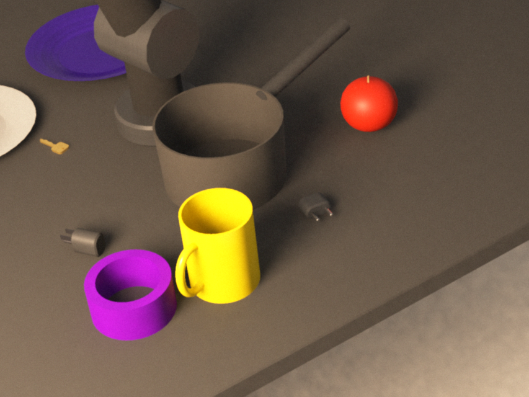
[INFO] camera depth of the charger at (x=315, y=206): 1.38 m.
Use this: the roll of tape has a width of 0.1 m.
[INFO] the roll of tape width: 0.1 m.
